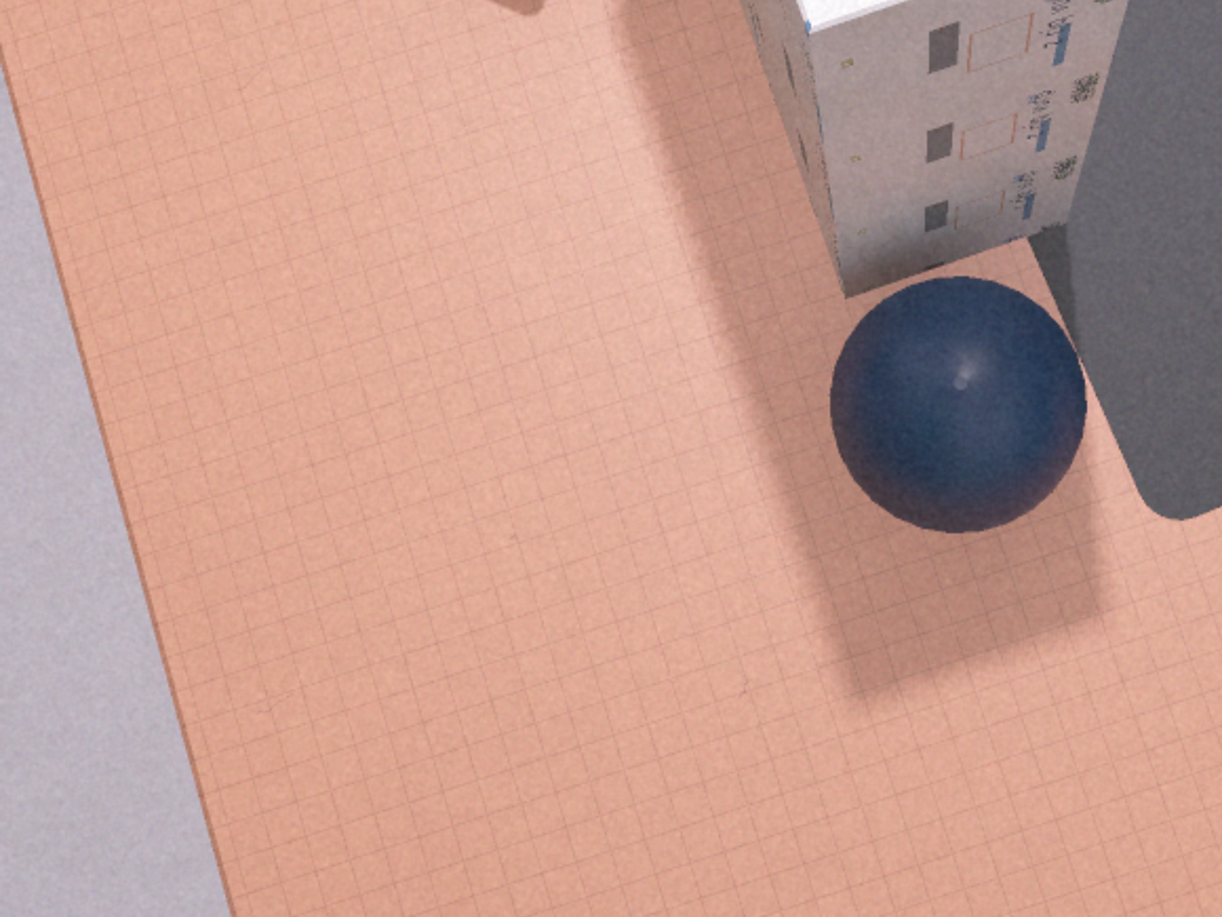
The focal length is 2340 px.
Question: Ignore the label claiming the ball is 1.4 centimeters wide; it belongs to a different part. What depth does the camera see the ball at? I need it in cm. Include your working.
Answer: Actual size ≈ 5.8 cm
Endpoints: (831, 404), (1086, 404)
Size in pixels = 1086 - 831 = 255 px
Depth = focal length * actual size / size in pixels = 2340 * 5.8 / 255 = 53.2 cm
